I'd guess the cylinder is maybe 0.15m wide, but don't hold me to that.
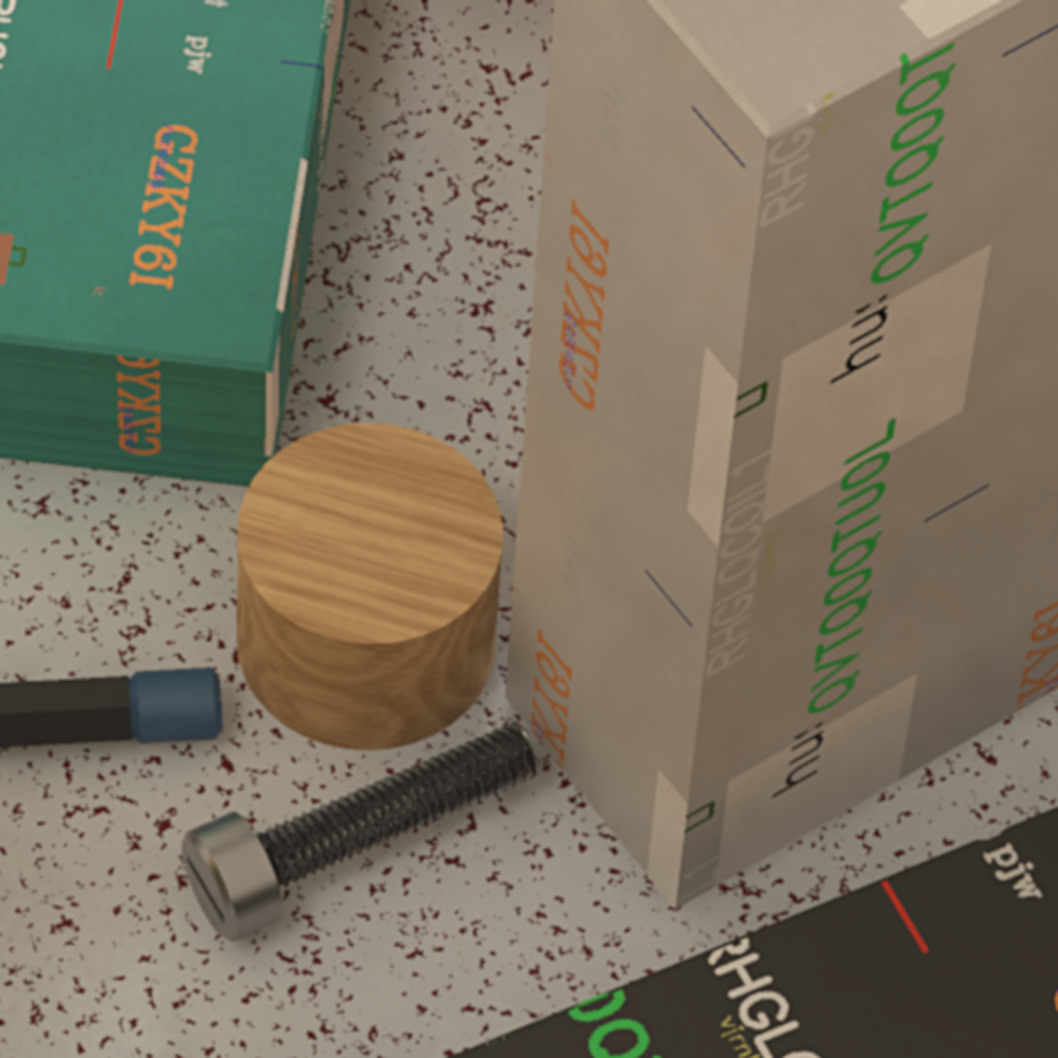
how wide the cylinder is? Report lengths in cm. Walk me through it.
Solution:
Distance ≈ 81.3 cm
Edge pixels: (237, 587), (498, 587)
Apparent size = 498 - 237 = 261 px
Focal length ≈ 6410 px
Actual size = distance · apparent size / focal length = 81.3 · 261 / 6410 = 3.3 cm
